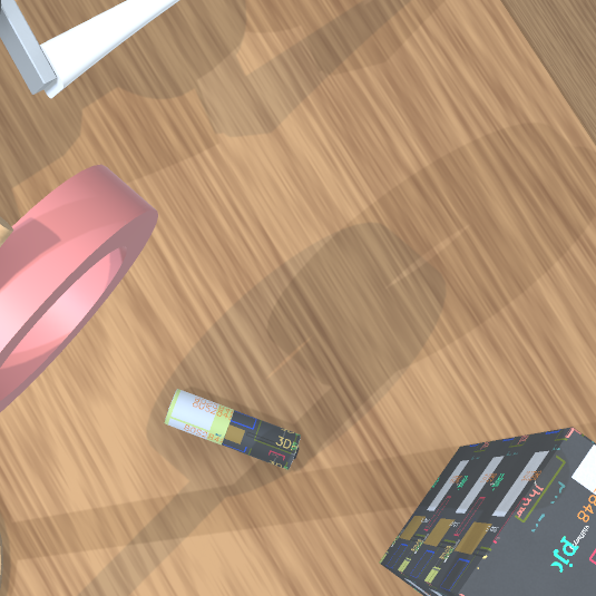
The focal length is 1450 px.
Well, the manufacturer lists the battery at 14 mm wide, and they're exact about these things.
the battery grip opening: 14 mm
